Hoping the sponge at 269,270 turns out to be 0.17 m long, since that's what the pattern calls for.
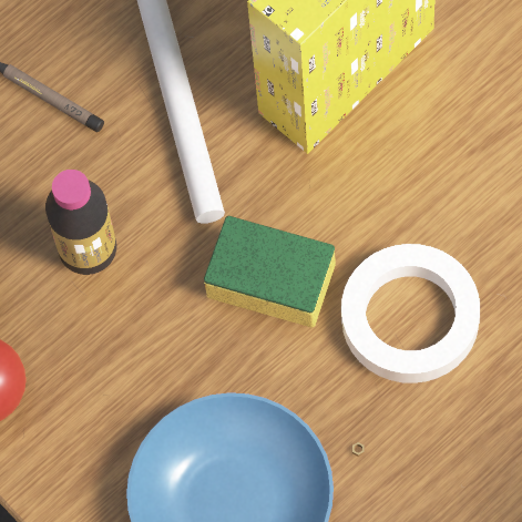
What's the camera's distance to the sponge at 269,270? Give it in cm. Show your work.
Physical span ≈ 10.0 cm
Edges: (212, 254), (328, 287)
Span in the image = √((328 - 212)² + (287 - 254)²) = 121 px
Focal length ≈ 2510 px
Distance from the camera = focal length · physical span / span in the image = 2510 · 10.0 / 121 = 207.4 cm
